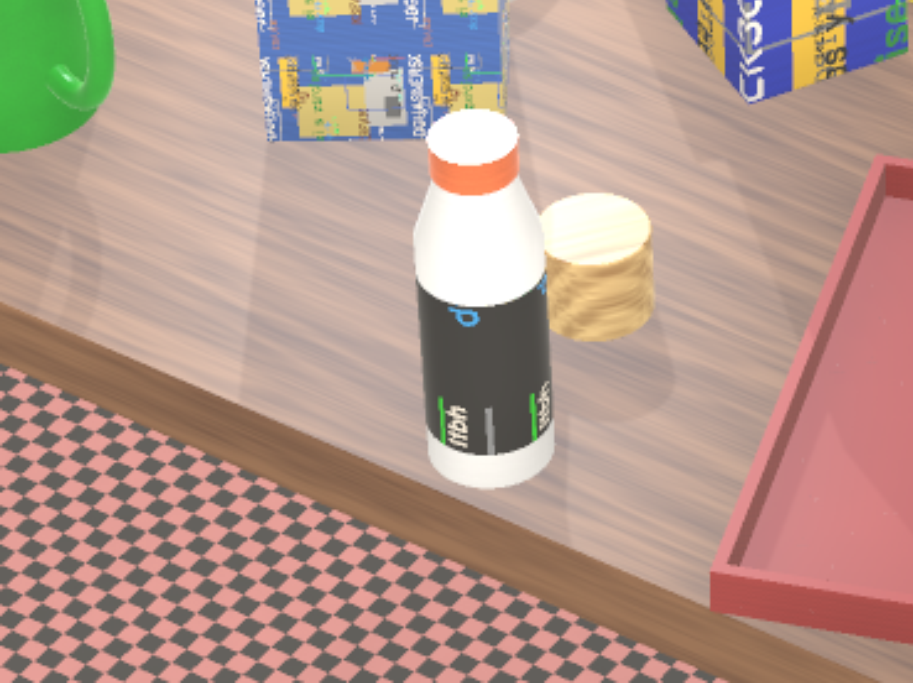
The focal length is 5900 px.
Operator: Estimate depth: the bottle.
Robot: 1.96 m
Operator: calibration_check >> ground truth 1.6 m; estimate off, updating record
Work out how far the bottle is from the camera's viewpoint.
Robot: 1.6 m
